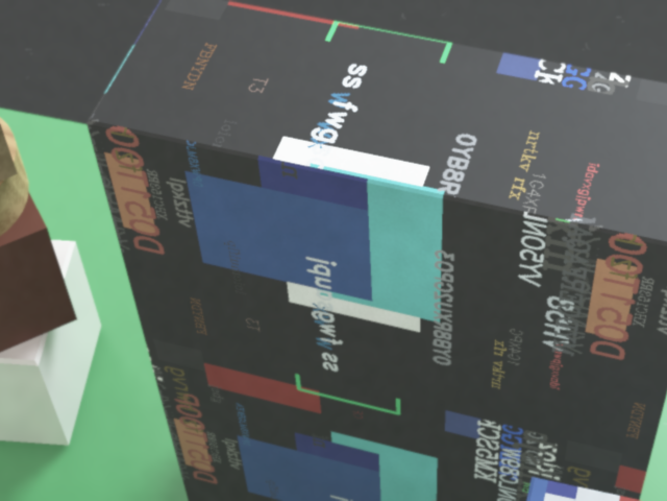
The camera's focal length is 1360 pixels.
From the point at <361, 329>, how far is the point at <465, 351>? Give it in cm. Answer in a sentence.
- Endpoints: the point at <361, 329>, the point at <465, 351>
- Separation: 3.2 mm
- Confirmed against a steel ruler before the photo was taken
About 3.2 cm, going by the photo. Is 3.2 mm a typo?
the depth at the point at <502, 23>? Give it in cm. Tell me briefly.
Around 162.5 cm.
